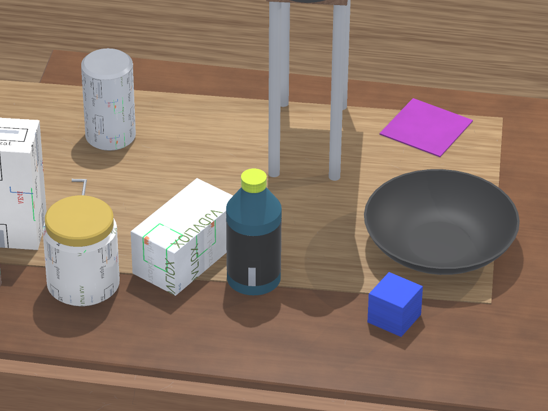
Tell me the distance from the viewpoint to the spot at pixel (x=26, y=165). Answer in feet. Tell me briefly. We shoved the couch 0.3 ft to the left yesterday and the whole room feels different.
I'd say 8.8 ft.
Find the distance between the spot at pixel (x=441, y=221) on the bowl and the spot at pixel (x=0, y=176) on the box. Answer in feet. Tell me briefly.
Just about 1.8 ft.
